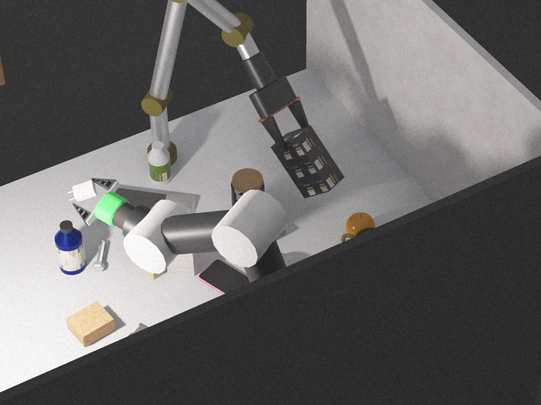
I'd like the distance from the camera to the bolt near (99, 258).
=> 326cm
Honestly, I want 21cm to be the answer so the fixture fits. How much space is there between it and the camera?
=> 326cm
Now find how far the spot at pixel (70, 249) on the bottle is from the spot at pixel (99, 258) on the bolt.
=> 10cm
